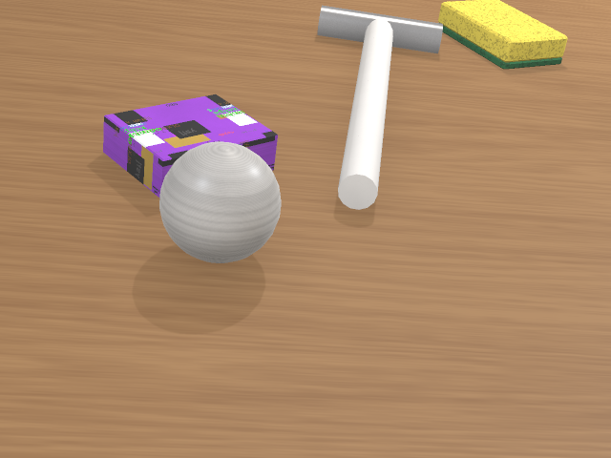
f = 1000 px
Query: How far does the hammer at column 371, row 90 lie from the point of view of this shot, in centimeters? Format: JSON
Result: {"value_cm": 74.4}
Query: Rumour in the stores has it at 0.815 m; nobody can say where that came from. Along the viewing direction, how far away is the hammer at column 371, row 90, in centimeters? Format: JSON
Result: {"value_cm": 74.4}
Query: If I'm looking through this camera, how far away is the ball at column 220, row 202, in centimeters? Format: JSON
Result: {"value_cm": 51.9}
